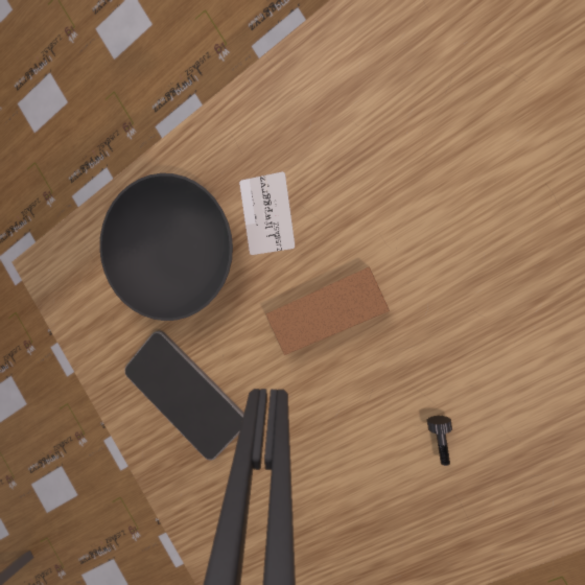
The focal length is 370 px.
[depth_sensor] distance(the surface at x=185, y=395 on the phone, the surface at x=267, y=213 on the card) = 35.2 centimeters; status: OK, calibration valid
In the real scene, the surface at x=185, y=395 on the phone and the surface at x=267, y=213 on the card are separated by 35.2 centimeters, point to point.
